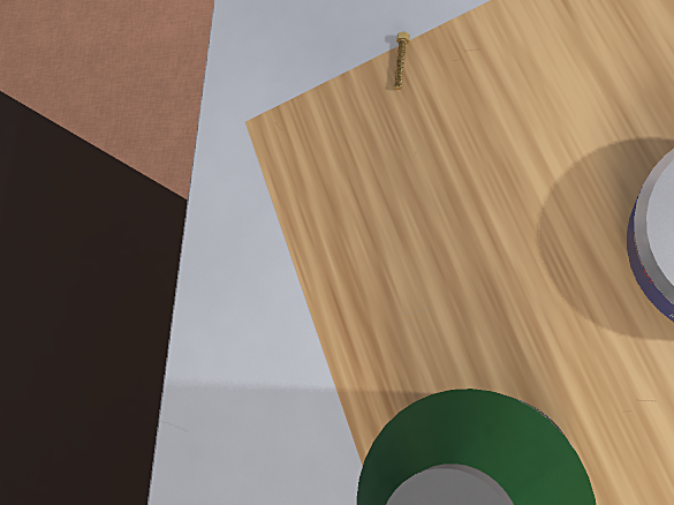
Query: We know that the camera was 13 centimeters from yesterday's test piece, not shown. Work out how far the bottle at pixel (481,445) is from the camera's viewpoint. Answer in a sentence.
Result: It's 16.7 centimeters away.
